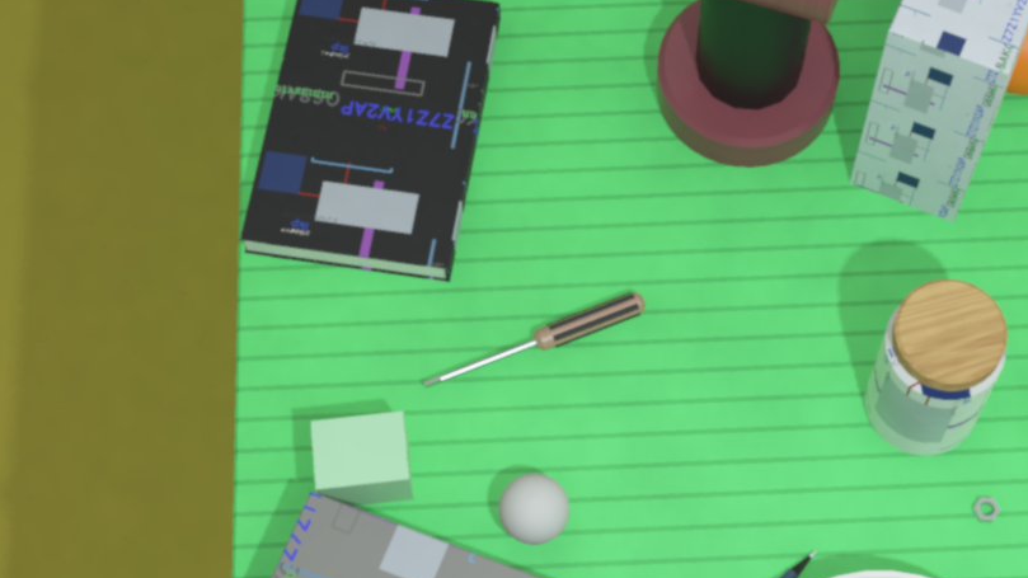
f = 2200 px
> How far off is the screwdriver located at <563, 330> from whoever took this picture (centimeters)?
128cm
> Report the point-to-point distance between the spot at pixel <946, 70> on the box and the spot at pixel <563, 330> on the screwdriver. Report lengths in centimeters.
27cm
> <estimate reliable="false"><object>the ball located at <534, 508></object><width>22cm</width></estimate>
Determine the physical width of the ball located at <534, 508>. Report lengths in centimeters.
4cm
